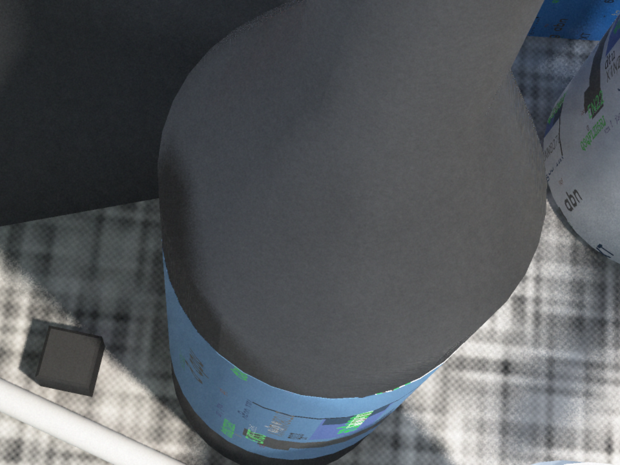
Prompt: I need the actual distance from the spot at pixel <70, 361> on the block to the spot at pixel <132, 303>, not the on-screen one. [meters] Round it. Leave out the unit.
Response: 0.03

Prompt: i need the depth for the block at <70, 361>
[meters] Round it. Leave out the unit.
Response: 0.38

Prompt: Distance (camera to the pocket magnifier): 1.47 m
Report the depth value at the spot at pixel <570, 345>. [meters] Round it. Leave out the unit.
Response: 0.42

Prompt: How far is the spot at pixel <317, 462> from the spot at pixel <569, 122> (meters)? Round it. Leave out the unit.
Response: 0.14

